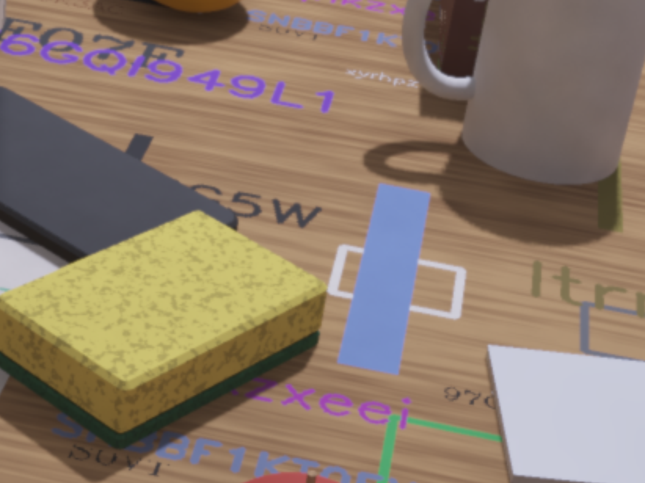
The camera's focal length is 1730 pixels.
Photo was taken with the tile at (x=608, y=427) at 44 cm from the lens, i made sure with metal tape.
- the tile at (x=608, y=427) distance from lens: 44 cm
